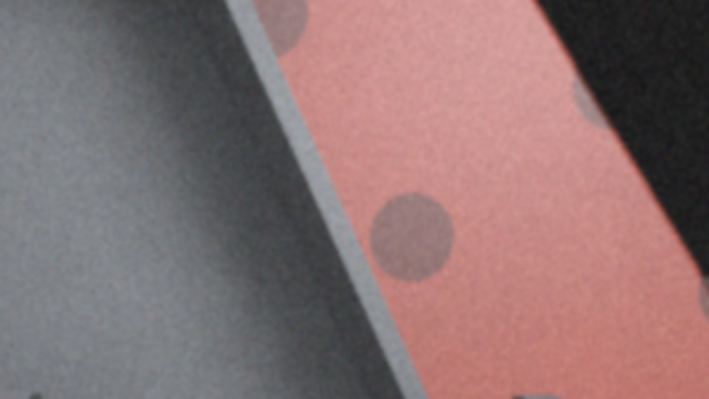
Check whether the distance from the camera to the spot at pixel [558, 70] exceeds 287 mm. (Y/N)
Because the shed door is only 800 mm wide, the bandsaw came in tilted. N.
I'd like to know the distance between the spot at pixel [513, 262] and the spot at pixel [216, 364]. Looks like 69 mm.
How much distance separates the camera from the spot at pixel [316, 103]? Close to 190 mm.
